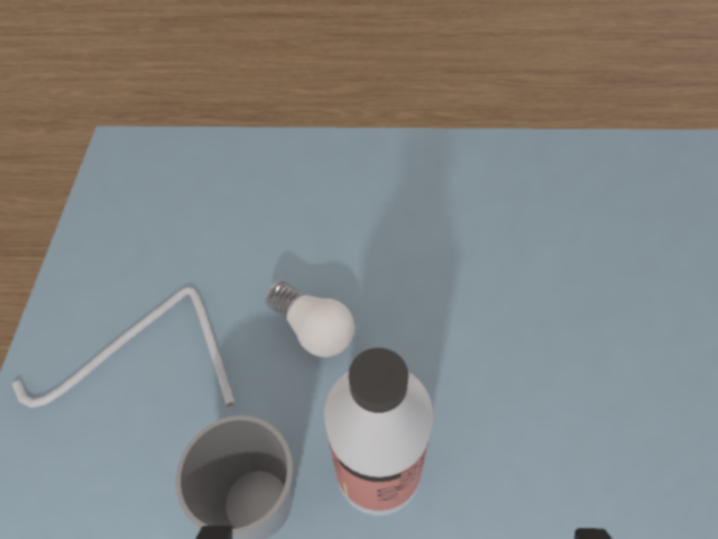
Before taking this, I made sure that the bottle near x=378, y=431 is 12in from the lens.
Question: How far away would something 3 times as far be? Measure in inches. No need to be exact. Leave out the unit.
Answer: 36

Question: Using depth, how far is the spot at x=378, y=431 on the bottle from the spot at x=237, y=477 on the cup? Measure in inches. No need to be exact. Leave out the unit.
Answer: 7

